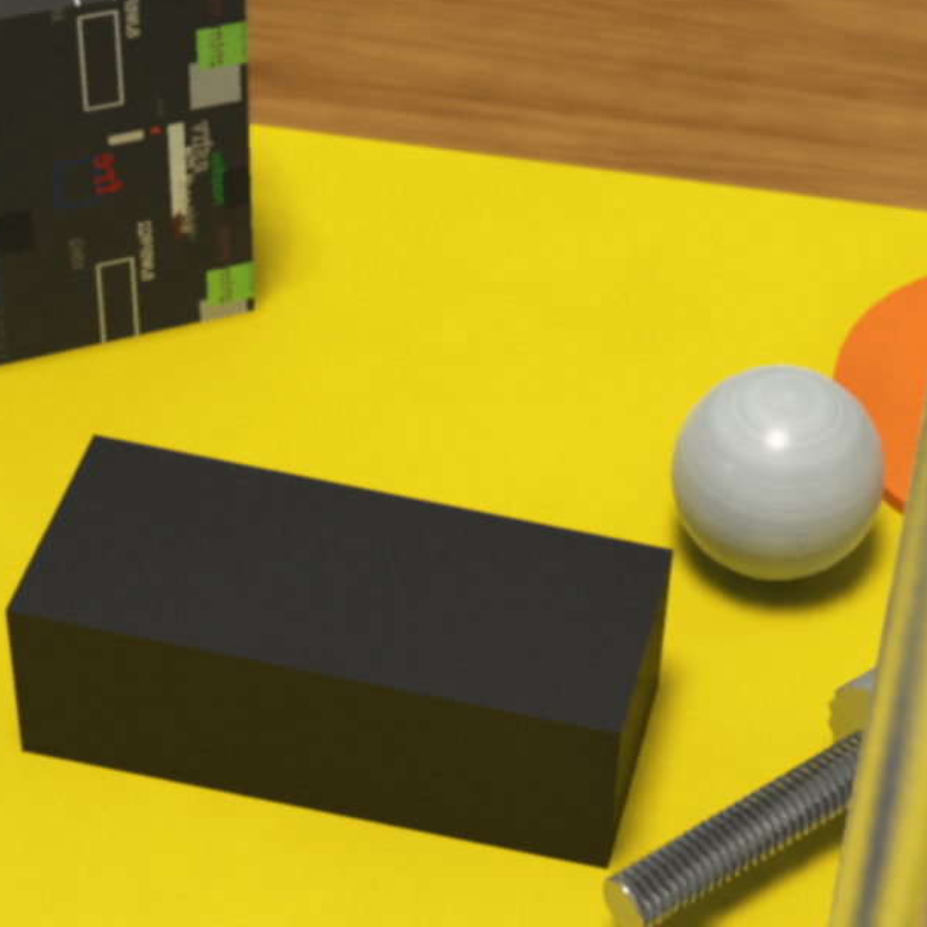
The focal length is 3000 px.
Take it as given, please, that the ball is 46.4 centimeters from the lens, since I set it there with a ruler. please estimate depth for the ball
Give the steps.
Distance from the camera ≈ 46.4 cm (from the question)
Answer: 46.4 cm
